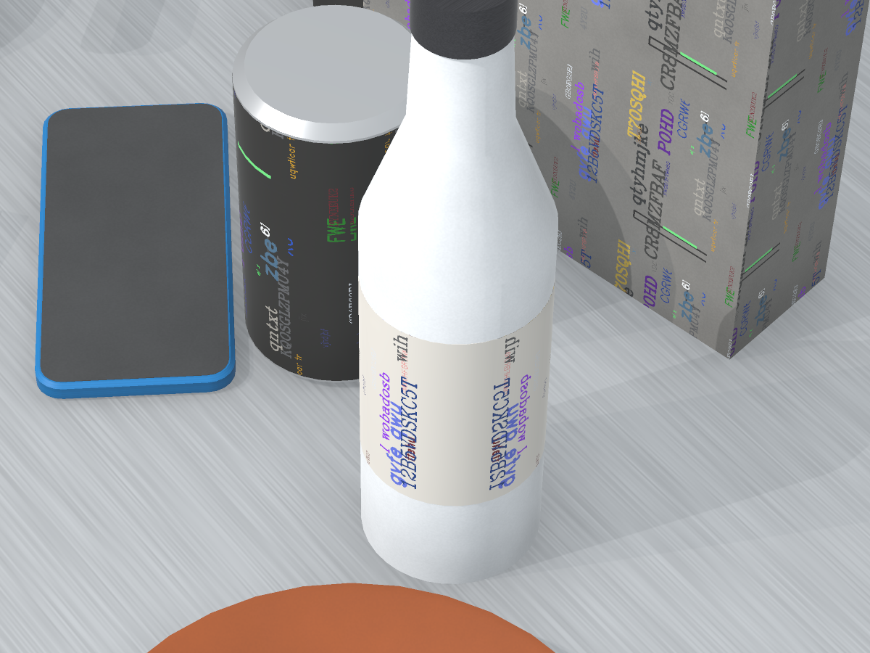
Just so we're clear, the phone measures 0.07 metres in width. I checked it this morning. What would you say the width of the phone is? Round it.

0.07 metres

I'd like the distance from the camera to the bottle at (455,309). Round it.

around 0.83 metres

